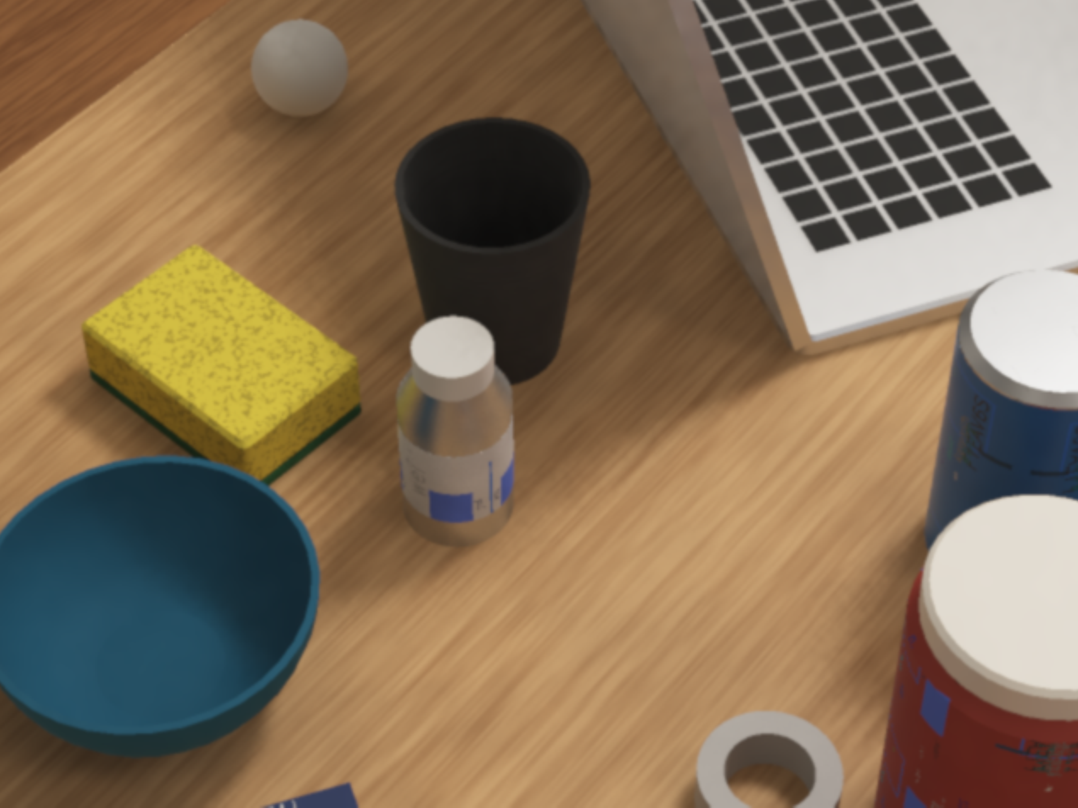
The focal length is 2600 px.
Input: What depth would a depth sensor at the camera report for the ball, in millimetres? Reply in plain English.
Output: 1137 mm.
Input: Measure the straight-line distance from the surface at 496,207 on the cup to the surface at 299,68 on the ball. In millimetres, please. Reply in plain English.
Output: Roughly 132 mm.
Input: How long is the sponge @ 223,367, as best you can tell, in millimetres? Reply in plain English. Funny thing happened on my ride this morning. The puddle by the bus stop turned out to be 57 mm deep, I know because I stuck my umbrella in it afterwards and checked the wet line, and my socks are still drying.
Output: It measures roughly 101 mm.
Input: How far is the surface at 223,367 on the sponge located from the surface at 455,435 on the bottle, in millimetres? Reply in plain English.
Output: That's roughly 116 mm.
